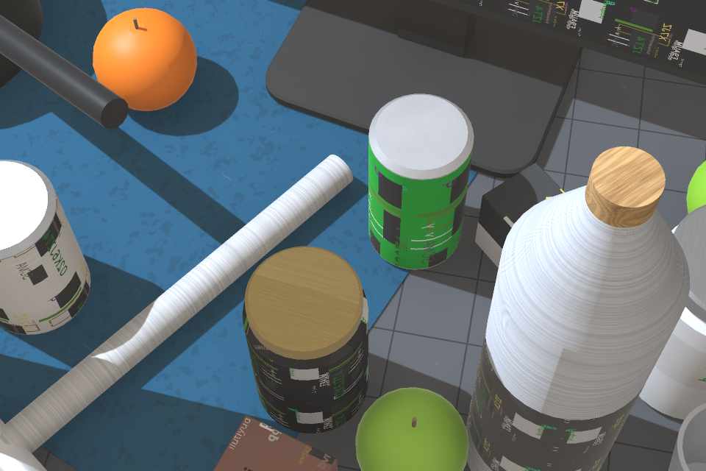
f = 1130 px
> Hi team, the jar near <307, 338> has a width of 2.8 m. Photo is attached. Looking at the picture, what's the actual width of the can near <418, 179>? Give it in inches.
2.5 inches
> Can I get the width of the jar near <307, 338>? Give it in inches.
Roughly 2.8 inches. The 2.8 m figure must have the wrong number or unit.
